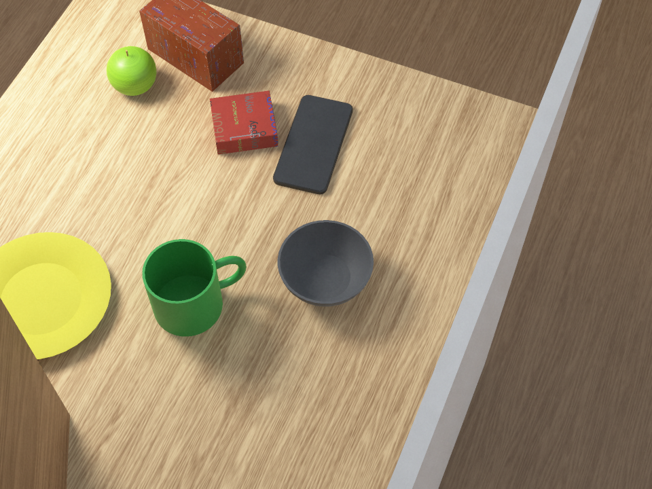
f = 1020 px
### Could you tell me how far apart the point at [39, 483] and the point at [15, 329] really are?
0.163 m

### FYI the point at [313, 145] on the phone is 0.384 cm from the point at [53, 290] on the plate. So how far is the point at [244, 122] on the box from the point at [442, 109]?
0.273 m

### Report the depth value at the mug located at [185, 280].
1.264 m

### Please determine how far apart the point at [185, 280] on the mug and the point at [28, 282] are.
0.193 m

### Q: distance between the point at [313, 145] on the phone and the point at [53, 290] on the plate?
It looks closer to 0.384 m, so I'd double-check that 0.384 cm.

